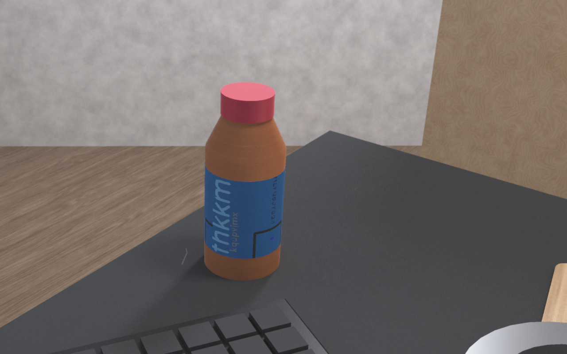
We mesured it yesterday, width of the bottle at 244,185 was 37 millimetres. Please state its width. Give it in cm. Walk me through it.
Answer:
Real size = 3.7 cm (as stated)
There's nothing to calculate: the width is 3.7 cm.
